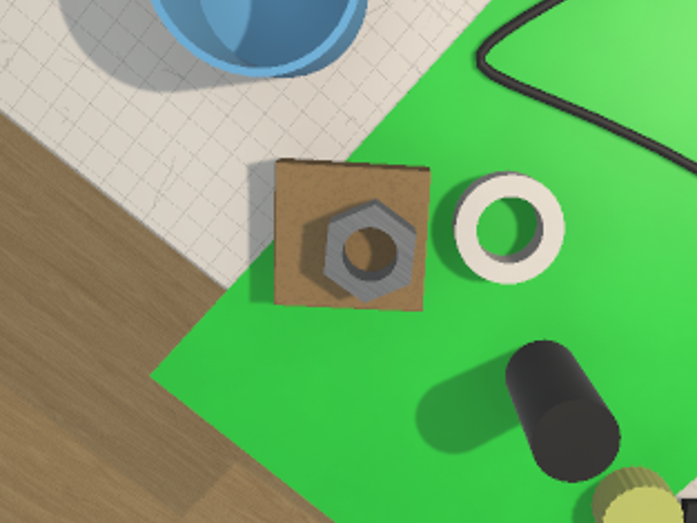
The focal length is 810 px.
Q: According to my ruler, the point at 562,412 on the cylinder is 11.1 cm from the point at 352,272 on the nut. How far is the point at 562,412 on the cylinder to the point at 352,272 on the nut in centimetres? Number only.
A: 11.1
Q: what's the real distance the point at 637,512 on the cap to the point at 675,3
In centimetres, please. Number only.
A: 25.3
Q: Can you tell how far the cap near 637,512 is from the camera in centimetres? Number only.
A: 40
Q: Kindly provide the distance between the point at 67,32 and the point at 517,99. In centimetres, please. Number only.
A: 20.6
